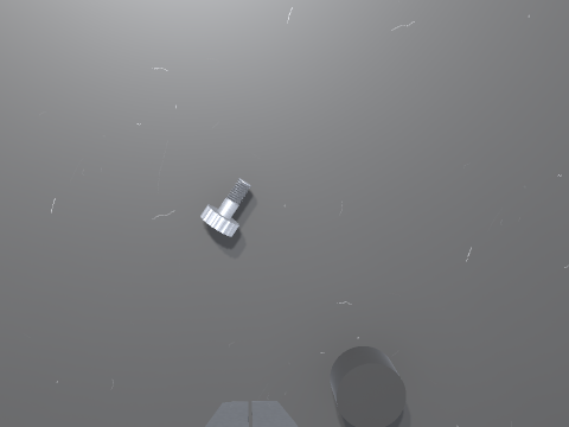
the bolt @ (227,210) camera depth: 32.9 cm
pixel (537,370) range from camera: 36.5 cm
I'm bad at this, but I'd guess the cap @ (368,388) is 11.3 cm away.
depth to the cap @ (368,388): 33.3 cm
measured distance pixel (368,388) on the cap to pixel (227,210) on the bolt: 11.4 cm
